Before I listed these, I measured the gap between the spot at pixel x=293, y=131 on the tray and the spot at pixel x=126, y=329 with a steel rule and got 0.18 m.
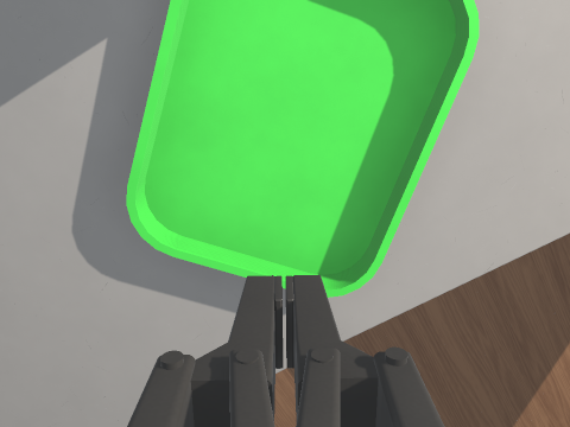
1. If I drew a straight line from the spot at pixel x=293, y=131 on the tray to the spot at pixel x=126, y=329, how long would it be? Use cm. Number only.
18
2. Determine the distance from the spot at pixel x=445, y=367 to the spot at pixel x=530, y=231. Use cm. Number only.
86.1
